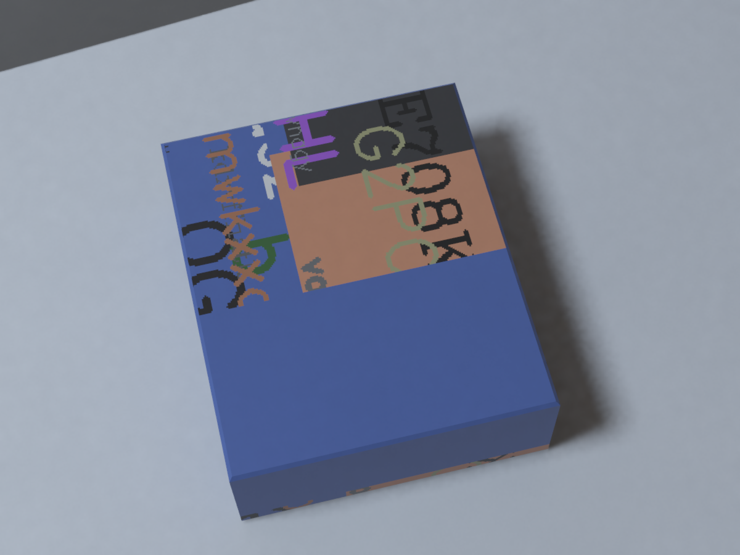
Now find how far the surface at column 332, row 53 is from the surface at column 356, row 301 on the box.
9.2 cm
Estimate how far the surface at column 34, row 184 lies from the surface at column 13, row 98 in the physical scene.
2.8 cm
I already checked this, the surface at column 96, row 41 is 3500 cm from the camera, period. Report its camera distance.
It looks closer to 87 cm, so I'd double-check that 3500 cm.
